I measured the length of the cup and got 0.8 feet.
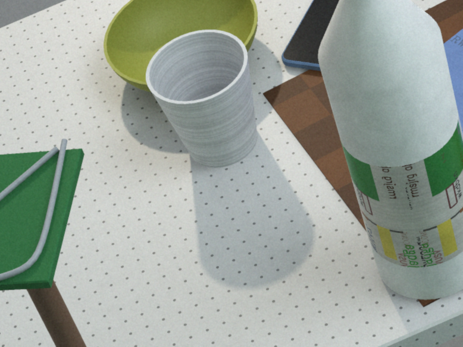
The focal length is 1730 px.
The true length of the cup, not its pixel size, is 0.8 feet.
